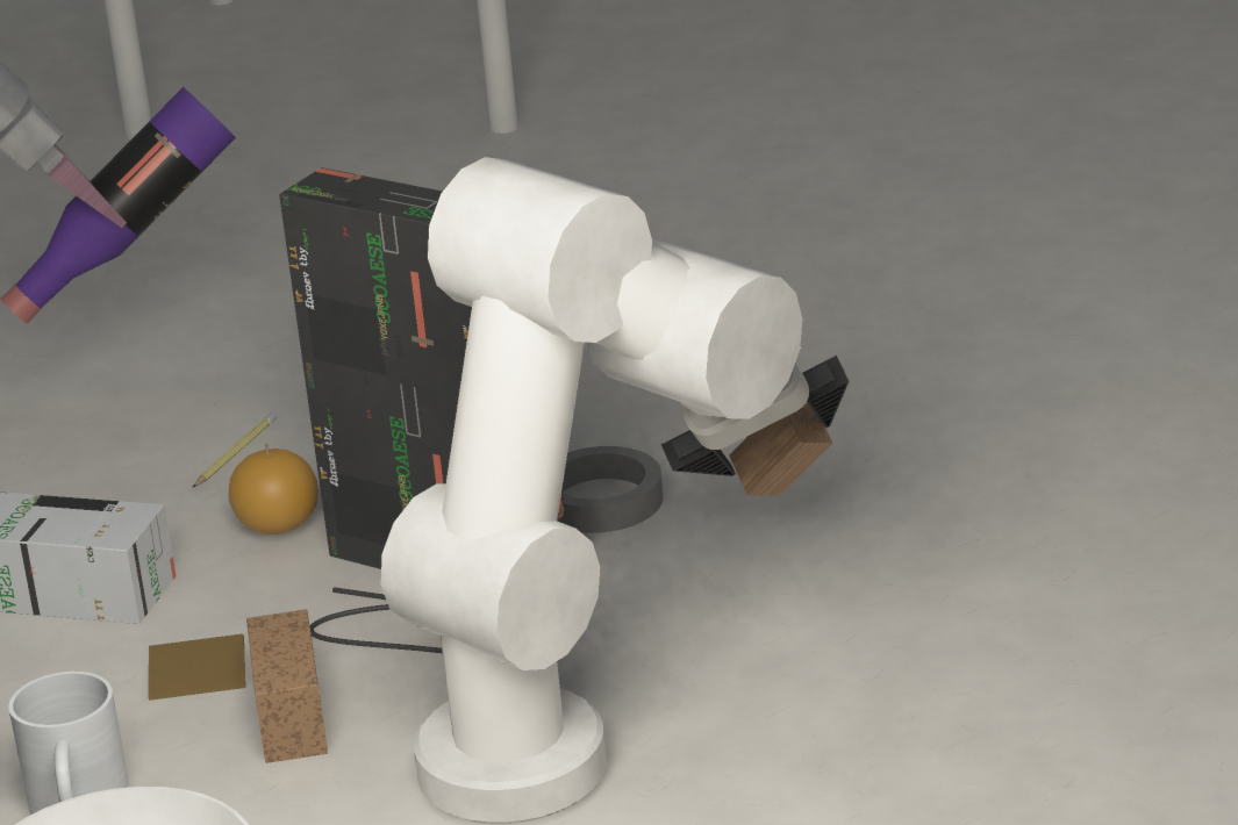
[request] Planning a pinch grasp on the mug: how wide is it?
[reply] 0.07 meters
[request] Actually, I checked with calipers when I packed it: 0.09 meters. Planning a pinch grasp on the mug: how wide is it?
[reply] 0.09 meters
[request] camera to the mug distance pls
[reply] 2.94 meters
